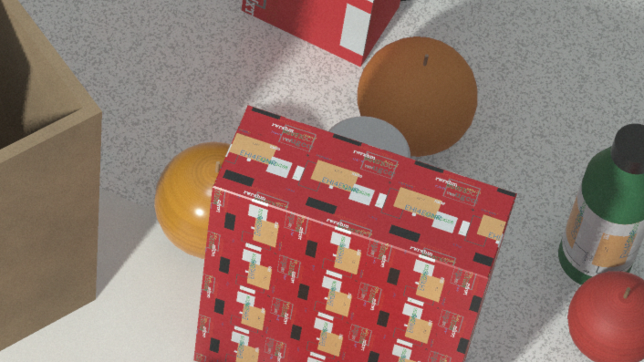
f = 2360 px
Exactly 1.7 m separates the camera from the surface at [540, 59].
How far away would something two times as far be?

3.4 m

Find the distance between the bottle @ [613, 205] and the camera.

1.52 m

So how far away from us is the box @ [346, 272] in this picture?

1.39 m

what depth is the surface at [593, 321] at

1.53 m

